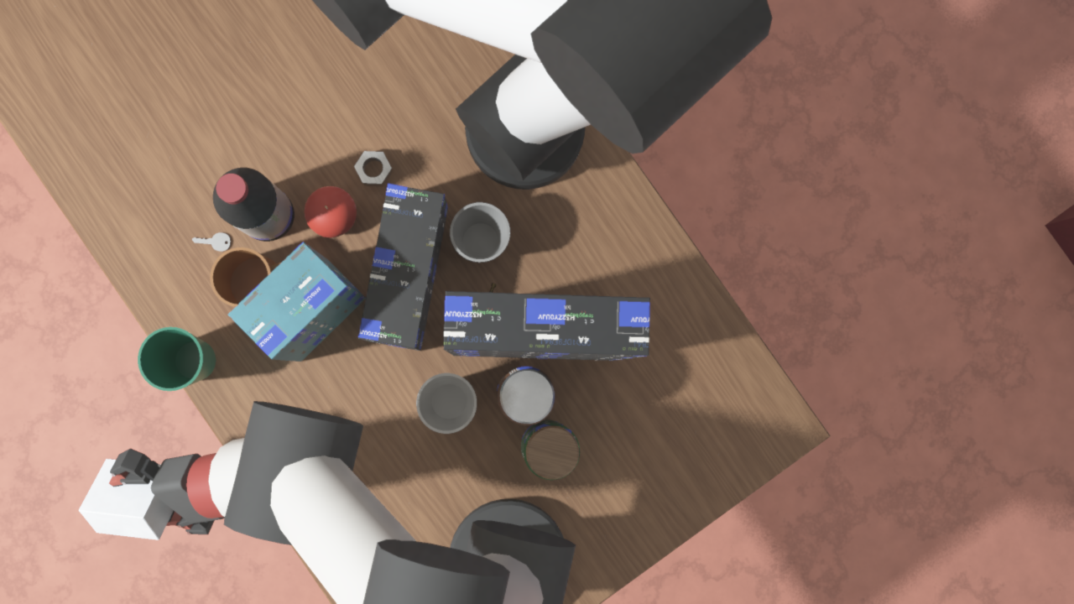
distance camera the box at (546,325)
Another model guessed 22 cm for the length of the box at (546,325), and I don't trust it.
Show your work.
Physical size ≈ 19.1 cm
Edges: (445, 323), (649, 329)
Size in the image = √((649 - 445)² + (329 - 323)²) = 204 px
Focal length ≈ 1060 px
Distance from the camera = focal length · physical size / size in the image = 1060 · 19.1 / 204 = 99.2 cm
